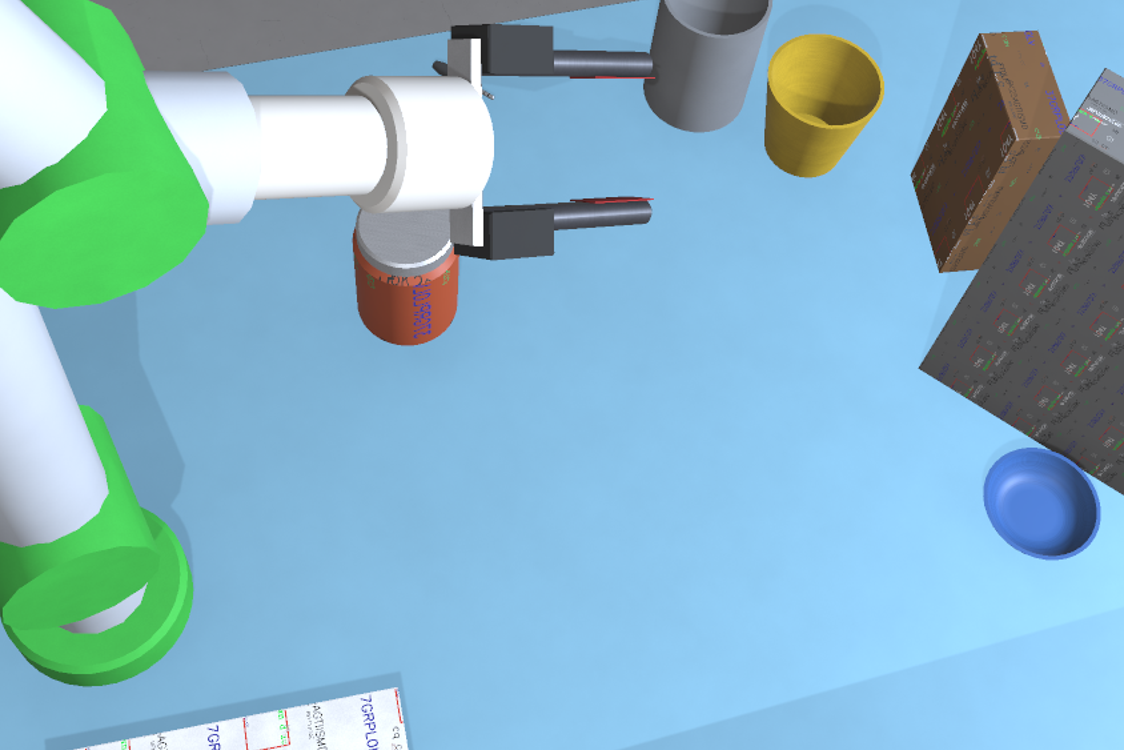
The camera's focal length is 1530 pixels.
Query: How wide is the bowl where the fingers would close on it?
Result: About 84 millimetres.
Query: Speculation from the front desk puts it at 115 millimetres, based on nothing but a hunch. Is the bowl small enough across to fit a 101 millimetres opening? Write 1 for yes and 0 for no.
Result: 1
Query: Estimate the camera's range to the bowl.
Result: About 1077 millimetres.
